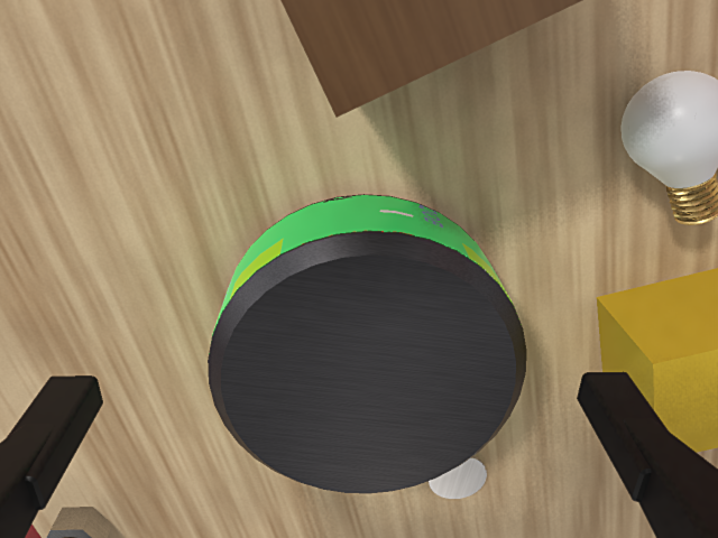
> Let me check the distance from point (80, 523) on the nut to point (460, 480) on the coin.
approx 13.8 cm
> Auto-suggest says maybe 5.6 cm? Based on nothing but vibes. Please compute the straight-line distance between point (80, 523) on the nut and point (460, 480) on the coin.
It's about 13.8 cm.
